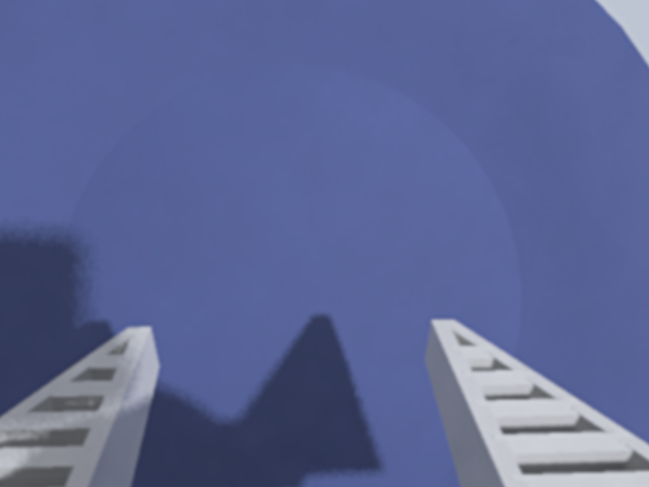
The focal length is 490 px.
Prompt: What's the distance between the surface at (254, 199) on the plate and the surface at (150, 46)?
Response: About 5.7 cm.

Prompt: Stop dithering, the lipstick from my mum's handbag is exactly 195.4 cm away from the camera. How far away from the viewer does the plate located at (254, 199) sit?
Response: About 15.5 cm.

